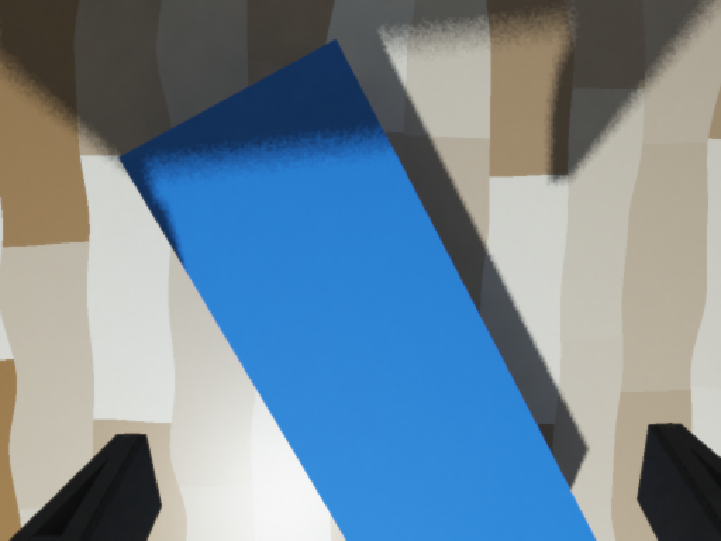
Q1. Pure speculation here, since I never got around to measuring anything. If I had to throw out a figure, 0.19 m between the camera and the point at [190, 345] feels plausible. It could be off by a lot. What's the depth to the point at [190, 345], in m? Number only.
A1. 0.205

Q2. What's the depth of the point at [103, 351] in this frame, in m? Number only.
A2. 0.203

